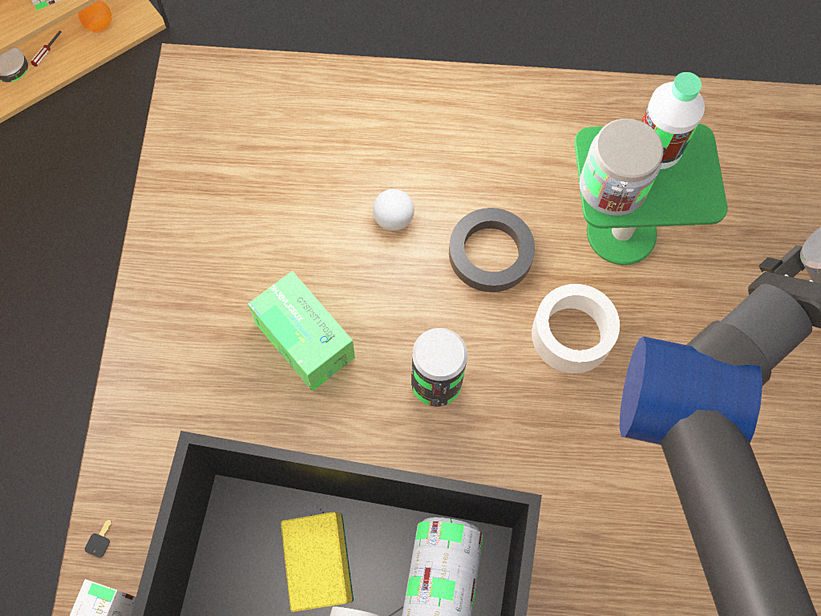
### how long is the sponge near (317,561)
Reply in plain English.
Along its longest axis, the sponge near (317,561) measures 4.1 inches.

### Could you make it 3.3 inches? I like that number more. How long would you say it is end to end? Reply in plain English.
The longest visible dimension of the sponge near (317,561) is 4.1 inches.

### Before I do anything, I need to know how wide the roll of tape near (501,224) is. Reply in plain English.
The roll of tape near (501,224) measures 4.5 inches across.

